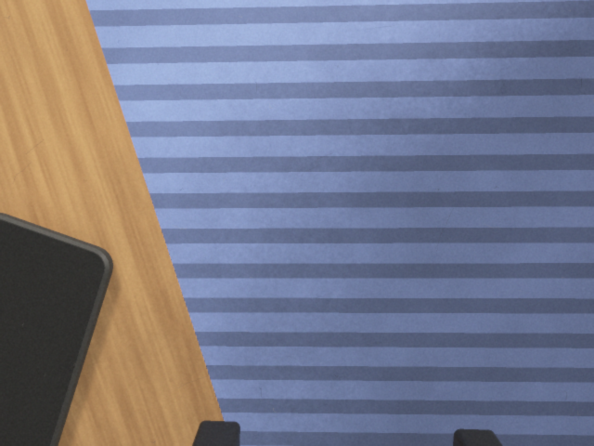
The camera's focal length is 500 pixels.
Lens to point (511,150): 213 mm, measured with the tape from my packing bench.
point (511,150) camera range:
213 mm
